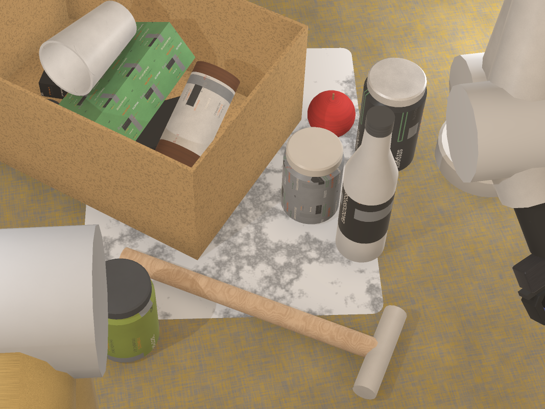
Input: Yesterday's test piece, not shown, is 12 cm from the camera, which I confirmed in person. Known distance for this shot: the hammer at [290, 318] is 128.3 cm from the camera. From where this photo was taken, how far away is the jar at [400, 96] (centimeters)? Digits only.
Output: 133.5
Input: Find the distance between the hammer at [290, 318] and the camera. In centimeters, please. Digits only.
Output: 128.3
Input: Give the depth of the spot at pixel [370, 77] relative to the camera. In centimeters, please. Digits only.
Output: 135.3
